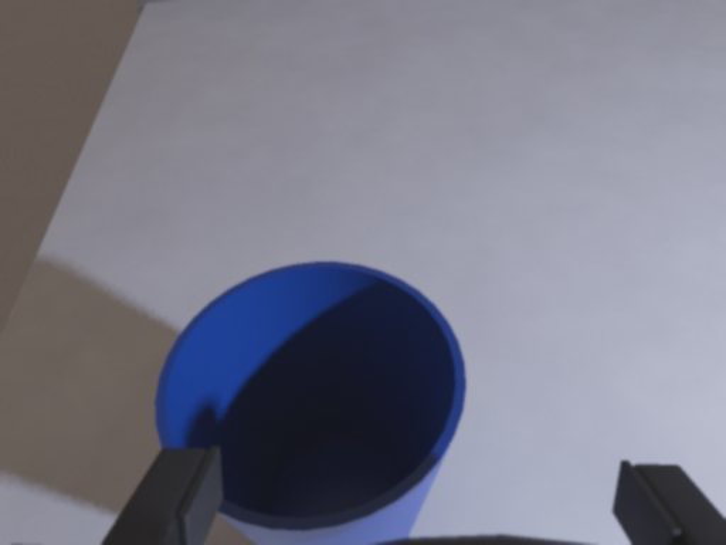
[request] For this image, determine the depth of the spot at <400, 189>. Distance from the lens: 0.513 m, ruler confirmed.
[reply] 0.513 m.
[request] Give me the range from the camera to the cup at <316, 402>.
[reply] About 0.313 m.
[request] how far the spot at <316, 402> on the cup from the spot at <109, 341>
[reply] About 0.187 m.
